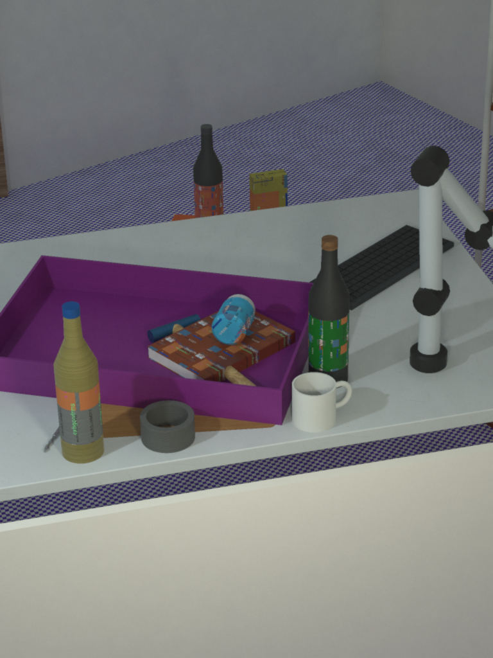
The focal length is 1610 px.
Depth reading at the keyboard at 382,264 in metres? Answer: 3.4 m
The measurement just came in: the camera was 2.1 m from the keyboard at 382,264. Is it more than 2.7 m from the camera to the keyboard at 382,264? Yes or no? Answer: no
